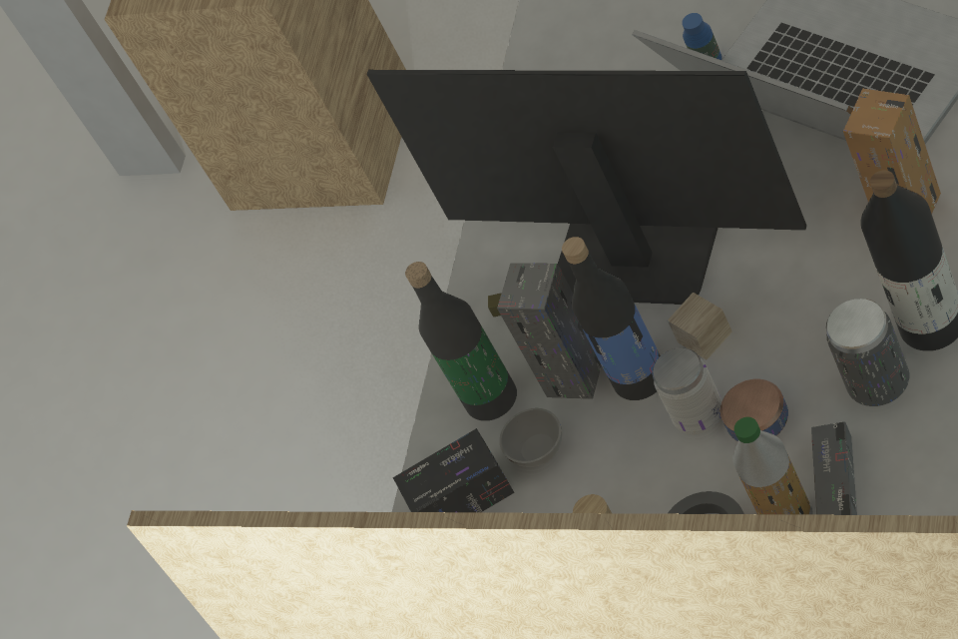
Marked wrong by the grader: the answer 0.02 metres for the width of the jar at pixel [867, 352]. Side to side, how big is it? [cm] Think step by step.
Distance from the camera ≈ 343.4 cm
Edges: (836, 363), (897, 341)
Size in pixels = √((897 − 836)² + (363 − 341)²) = 65 px
Focal length ≈ 2710 px
Real size = distance from the camera × size in pixels / focal length = 343.4 × 65 / 2710 = 8.2 cm
